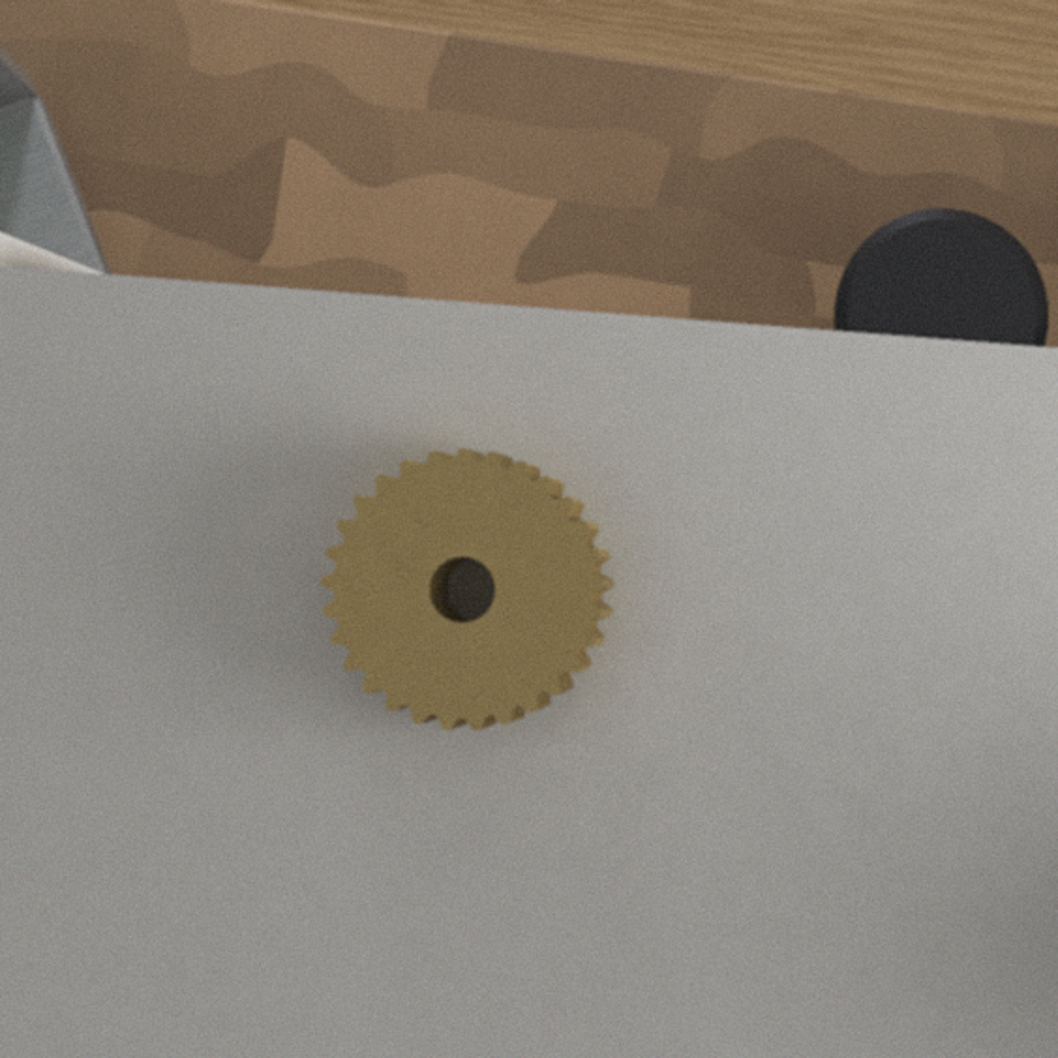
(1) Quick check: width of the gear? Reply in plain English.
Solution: 3.8 cm wide.
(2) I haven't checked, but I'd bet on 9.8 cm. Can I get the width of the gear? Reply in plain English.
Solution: 3.8 cm wide.
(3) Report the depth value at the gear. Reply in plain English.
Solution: Looks like 33.3 cm.
